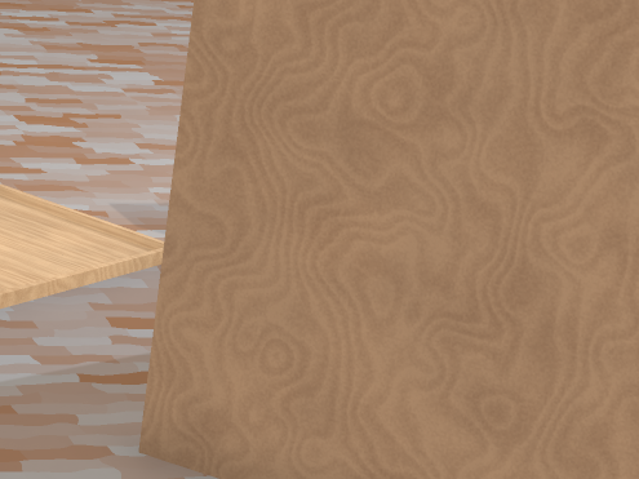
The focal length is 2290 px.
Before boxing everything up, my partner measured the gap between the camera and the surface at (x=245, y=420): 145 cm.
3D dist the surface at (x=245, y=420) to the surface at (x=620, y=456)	24 cm
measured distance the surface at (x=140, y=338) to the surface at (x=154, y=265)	18 cm
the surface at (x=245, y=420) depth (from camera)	145 cm
